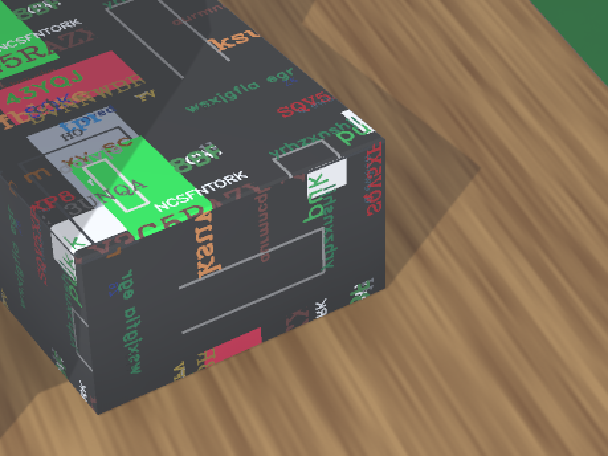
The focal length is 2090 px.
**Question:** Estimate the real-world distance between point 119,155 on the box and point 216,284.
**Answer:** about 46mm

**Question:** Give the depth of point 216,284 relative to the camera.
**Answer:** about 591mm

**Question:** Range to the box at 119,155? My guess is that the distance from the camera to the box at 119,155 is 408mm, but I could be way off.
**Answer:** about 594mm

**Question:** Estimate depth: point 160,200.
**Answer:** about 577mm

